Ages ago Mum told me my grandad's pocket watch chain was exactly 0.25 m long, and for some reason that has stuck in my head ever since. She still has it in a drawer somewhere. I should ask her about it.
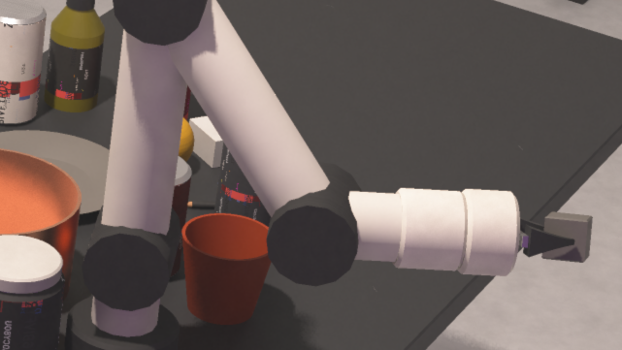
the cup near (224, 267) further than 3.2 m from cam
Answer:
no
